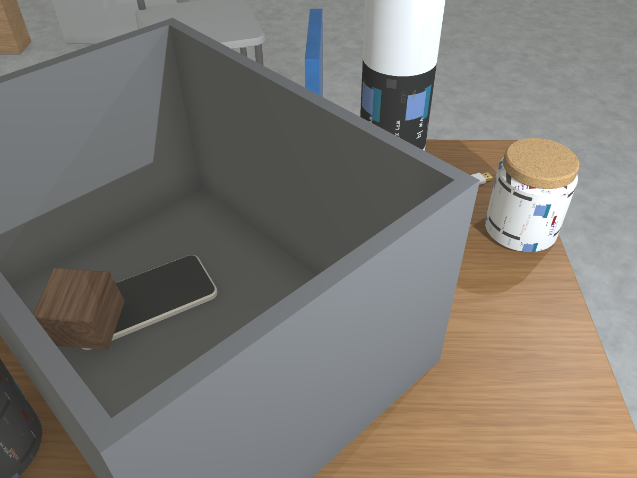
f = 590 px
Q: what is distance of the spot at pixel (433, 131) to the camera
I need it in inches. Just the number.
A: 97.8
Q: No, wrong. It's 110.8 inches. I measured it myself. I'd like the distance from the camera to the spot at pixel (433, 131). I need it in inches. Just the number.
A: 110.8
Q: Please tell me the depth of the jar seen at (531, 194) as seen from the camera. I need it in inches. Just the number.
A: 27.7
